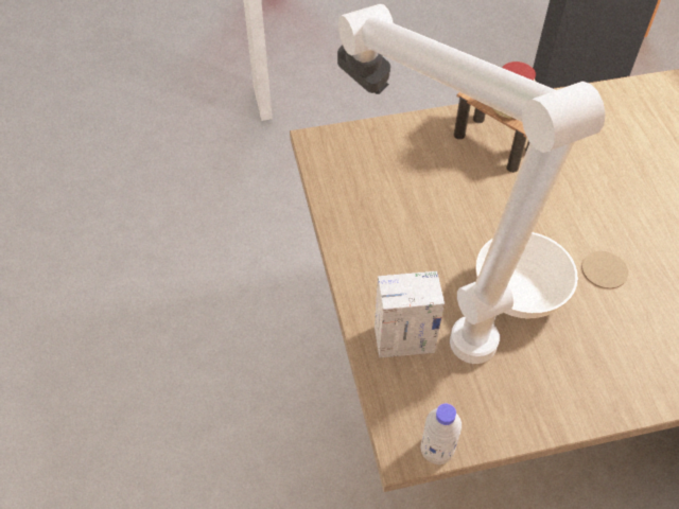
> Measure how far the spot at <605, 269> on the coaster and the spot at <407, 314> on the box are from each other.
0.462 meters.
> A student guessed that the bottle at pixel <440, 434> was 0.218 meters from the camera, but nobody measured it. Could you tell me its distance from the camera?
1.206 meters.
